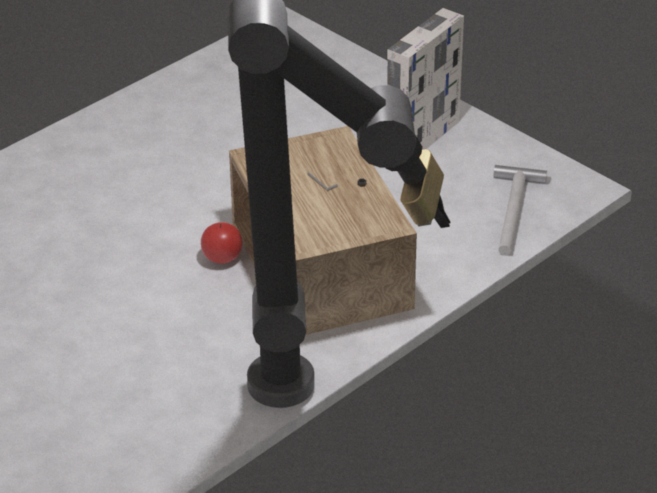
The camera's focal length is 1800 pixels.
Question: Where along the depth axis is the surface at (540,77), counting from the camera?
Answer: 5.5m

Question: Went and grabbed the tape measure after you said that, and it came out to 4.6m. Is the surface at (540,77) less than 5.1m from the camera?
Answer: yes

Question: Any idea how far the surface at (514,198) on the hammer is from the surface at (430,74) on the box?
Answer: 0.3m

